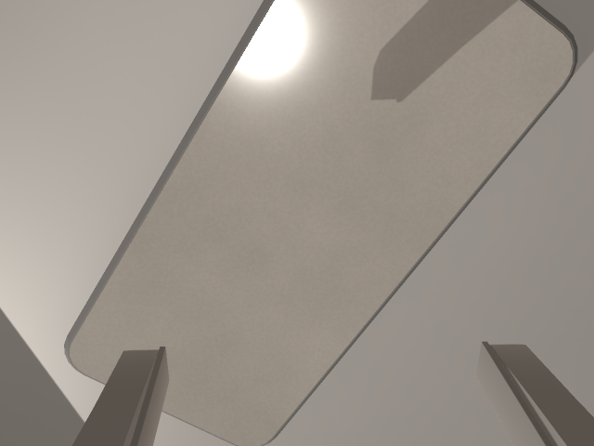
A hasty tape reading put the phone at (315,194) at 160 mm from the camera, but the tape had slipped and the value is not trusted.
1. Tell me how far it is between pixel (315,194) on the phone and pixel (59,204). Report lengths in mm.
67 mm
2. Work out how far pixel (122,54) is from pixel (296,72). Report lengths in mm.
42 mm
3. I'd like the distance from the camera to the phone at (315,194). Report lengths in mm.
131 mm
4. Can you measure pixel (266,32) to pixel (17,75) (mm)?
61 mm
